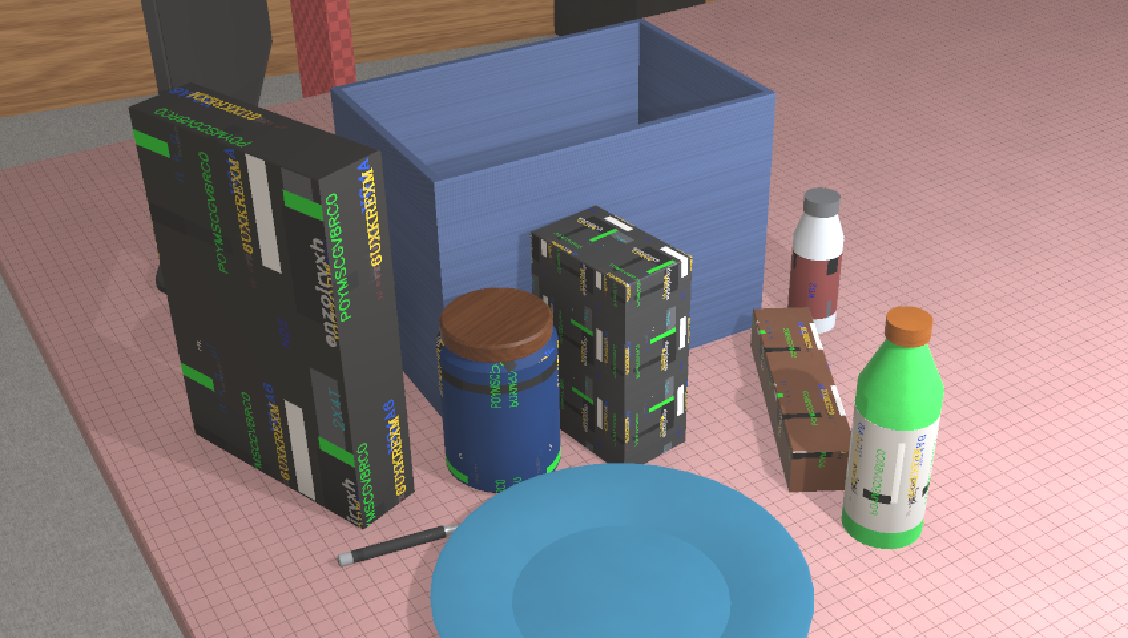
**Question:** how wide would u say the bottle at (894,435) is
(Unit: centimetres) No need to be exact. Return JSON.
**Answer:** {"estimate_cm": 6}

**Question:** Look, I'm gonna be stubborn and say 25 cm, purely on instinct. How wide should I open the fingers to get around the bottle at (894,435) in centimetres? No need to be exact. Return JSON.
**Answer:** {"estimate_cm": 6}

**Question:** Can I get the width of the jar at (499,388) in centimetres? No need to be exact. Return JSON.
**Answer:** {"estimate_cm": 8}

